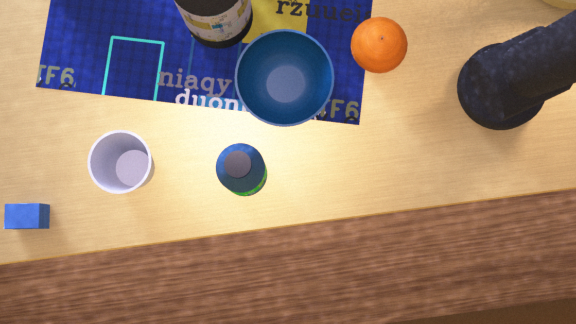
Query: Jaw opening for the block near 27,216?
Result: around 3 cm
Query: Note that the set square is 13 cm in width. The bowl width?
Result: around 12.2 cm
